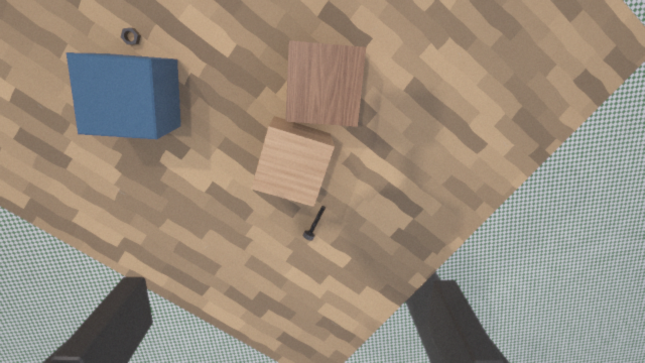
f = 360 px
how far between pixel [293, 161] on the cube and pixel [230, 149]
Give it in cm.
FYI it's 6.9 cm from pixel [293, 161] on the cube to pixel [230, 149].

6.9

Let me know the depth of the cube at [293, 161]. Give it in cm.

24.2

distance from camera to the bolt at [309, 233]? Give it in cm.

30.4

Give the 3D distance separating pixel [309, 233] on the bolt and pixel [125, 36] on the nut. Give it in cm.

20

